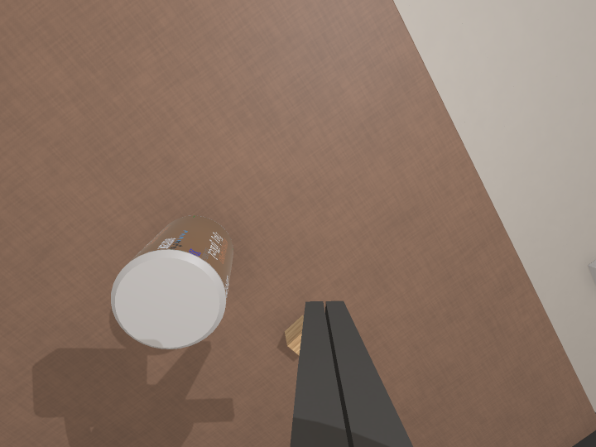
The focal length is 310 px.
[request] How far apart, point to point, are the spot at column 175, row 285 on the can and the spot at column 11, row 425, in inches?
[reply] 12.1
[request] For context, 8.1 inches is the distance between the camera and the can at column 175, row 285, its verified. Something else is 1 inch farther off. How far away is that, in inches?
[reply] 9.1
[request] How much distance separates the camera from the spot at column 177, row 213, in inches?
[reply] 12
